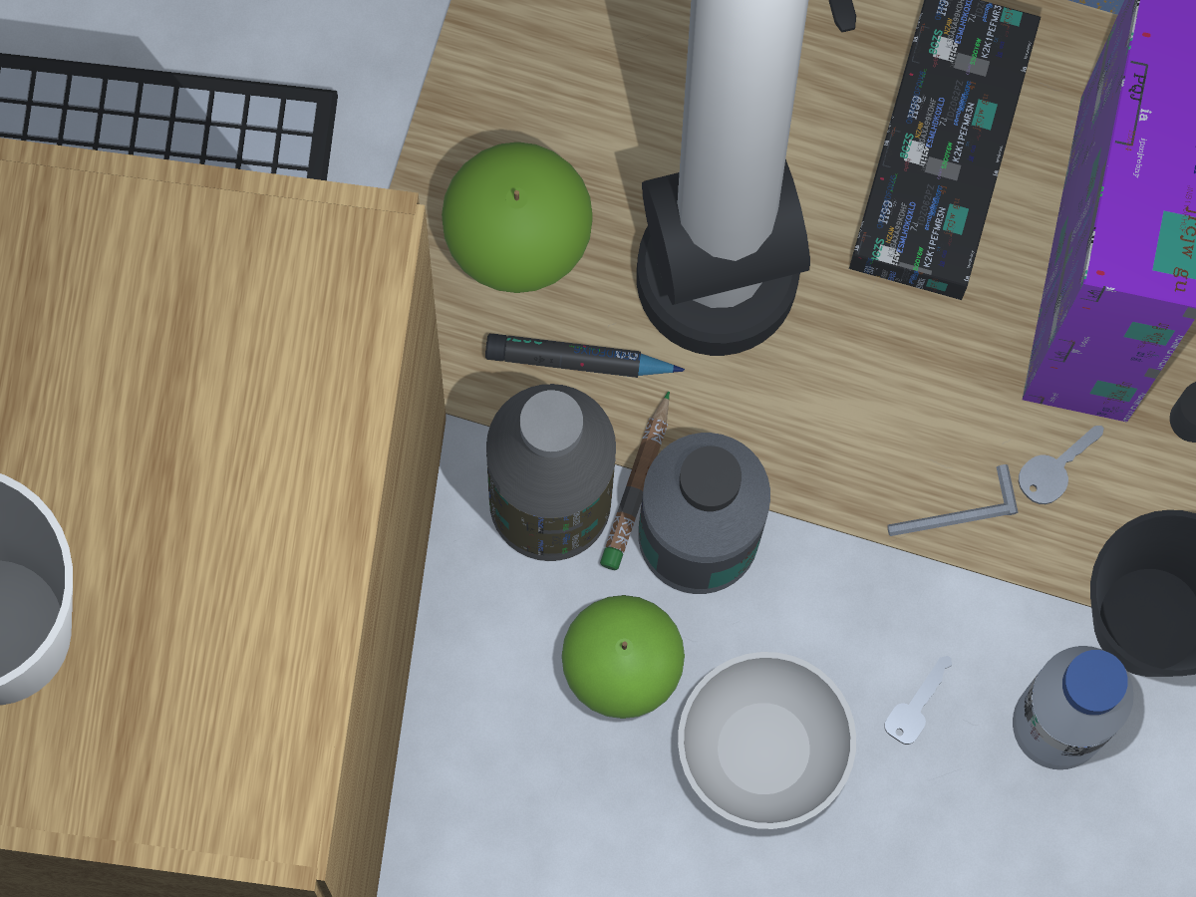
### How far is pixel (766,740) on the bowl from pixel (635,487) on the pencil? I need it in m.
0.15 meters

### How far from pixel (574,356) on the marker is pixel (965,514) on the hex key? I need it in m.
0.22 meters

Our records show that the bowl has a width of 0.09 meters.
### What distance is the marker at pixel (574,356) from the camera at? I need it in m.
2.04 meters

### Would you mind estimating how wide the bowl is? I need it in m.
0.09 meters

